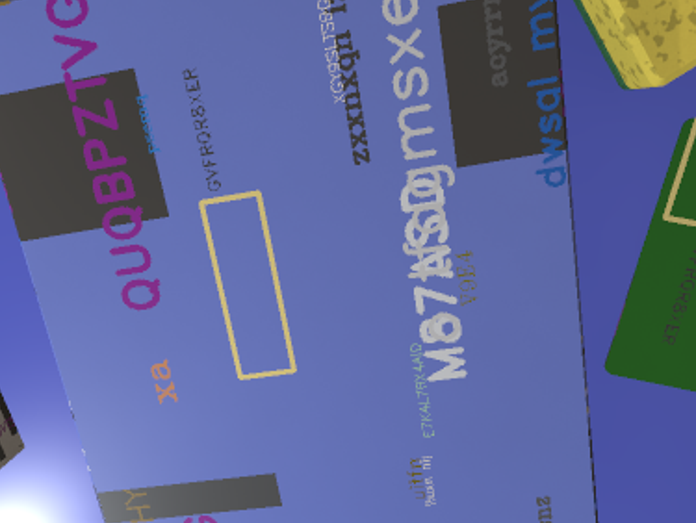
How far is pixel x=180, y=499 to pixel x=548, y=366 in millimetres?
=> That's roughly 111 millimetres.
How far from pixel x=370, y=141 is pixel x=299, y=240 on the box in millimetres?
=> roughly 30 millimetres
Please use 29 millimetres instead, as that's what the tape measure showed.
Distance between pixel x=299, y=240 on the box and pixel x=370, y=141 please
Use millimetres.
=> Straight line: 29 millimetres.
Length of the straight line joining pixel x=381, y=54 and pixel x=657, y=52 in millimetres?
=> It comes to 73 millimetres.
